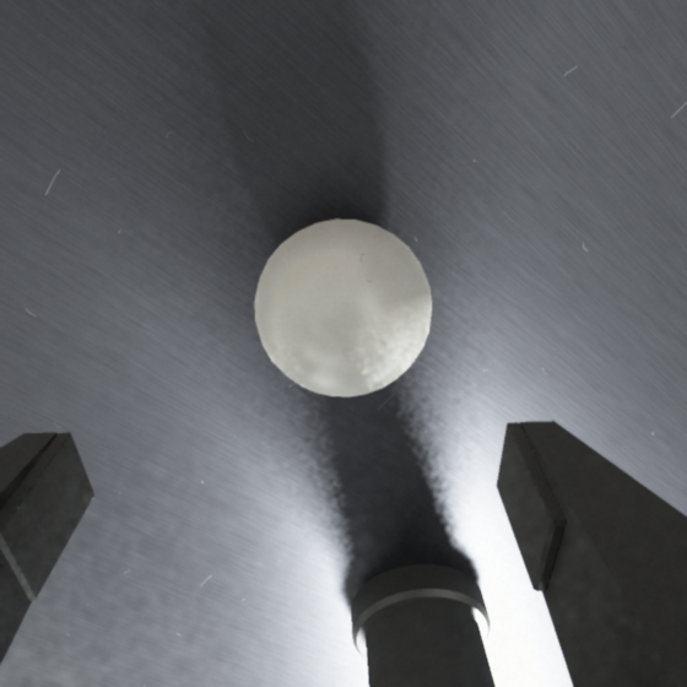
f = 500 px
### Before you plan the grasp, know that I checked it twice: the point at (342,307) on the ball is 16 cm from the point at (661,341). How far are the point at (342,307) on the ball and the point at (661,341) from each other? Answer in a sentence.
Between the point at (342,307) on the ball and the point at (661,341), the distance is 16 cm.

